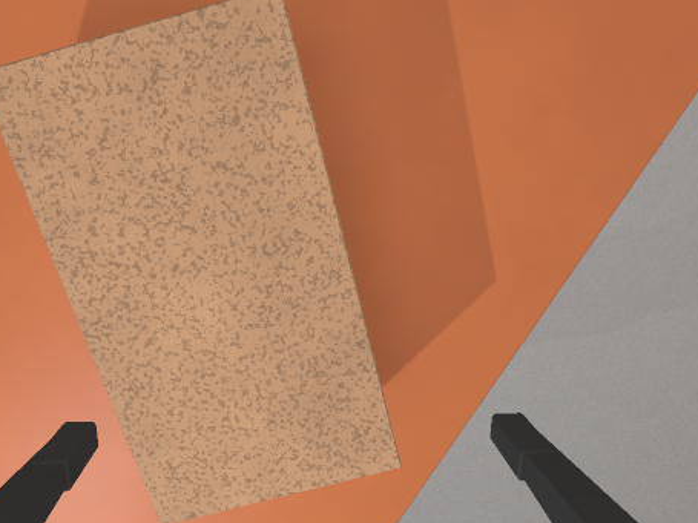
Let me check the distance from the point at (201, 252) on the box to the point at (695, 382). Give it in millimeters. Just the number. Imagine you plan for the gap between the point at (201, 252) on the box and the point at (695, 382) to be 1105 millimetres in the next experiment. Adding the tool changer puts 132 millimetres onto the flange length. 1331
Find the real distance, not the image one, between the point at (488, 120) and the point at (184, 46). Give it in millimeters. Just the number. 162
